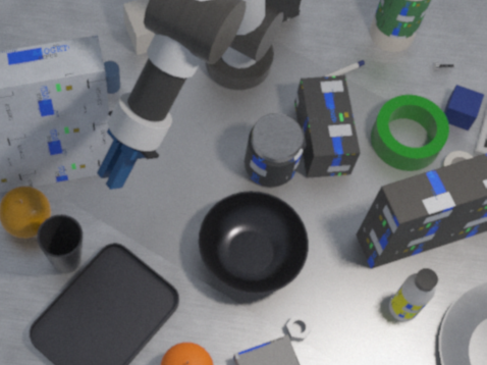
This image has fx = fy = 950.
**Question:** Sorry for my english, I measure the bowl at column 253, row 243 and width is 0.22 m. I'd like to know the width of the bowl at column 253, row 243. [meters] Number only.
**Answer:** 0.22

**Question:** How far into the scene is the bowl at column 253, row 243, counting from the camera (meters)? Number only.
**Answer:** 1.97

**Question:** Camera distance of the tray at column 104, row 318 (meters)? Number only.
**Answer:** 1.9

